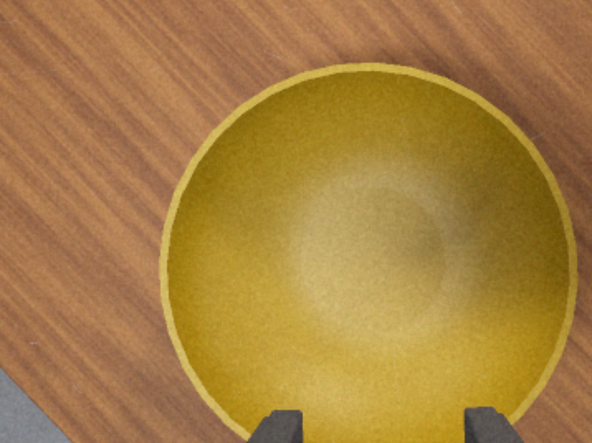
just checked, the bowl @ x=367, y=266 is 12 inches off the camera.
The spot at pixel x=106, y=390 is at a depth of 13 inches.
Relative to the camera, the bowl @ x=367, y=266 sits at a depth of 12 inches.
